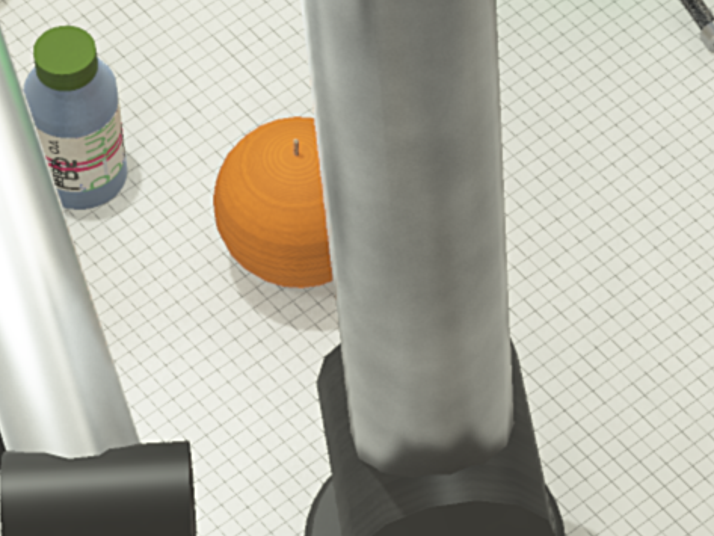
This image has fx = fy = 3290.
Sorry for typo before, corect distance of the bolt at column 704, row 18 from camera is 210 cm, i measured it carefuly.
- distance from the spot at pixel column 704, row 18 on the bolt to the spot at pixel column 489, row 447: 48.5 cm
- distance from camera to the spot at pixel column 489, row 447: 171.6 cm
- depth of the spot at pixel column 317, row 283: 196.6 cm
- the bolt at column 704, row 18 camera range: 210 cm
